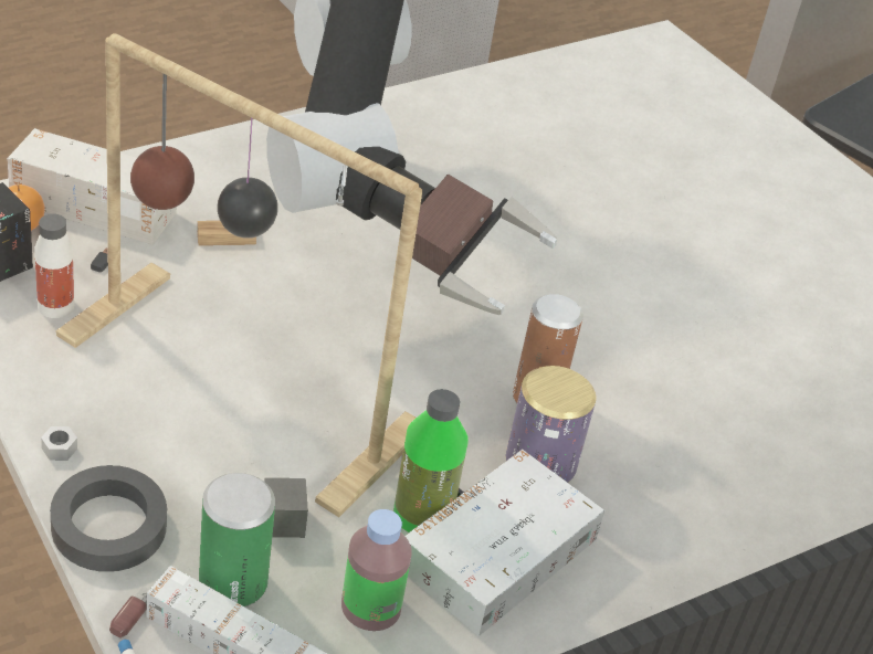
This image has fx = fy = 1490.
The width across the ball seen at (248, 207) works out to 6 cm.
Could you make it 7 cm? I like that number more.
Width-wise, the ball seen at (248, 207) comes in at 6 cm.
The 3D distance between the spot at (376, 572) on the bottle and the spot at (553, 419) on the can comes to 26 cm.
